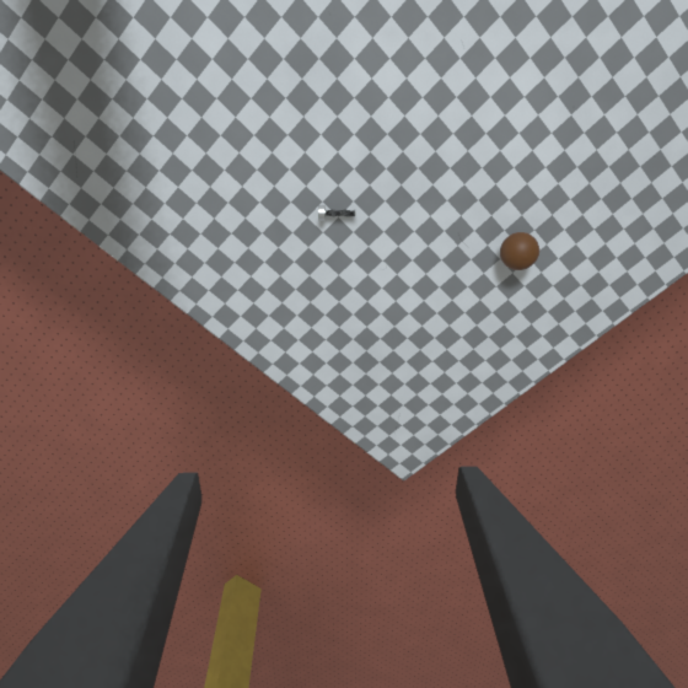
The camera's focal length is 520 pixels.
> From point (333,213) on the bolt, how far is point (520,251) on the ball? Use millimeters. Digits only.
143
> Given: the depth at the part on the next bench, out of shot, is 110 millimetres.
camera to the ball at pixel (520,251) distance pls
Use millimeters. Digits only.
389
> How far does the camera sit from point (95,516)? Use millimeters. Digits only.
1396
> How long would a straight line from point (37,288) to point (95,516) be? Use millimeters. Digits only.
663
